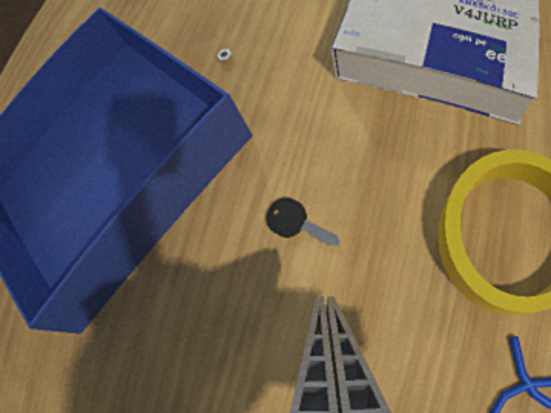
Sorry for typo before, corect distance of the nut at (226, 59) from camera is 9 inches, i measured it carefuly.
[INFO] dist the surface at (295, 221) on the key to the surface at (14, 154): 8 inches.
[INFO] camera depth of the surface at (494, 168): 6 inches.
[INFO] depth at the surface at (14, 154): 9 inches.
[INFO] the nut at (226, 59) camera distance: 9 inches.
